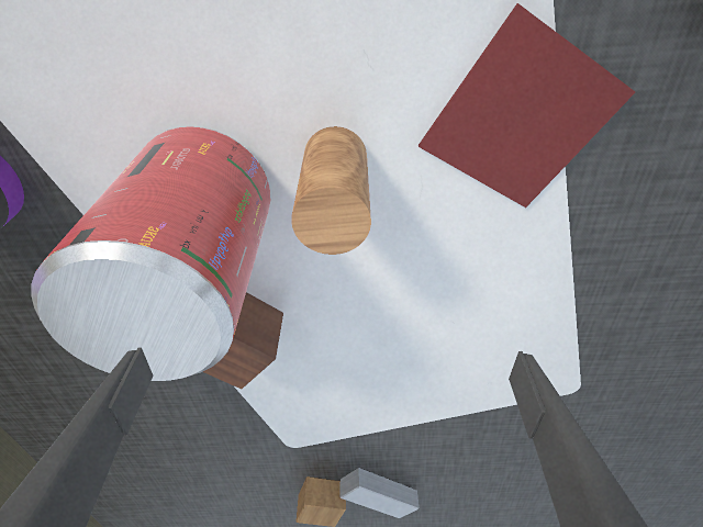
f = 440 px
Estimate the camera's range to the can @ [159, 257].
approx. 150 millimeters
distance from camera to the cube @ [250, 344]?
approx. 277 millimeters
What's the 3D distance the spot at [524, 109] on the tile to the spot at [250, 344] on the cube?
approx. 206 millimeters
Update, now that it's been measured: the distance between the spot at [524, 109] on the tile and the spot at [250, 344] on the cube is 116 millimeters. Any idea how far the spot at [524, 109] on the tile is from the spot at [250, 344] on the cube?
116 millimeters
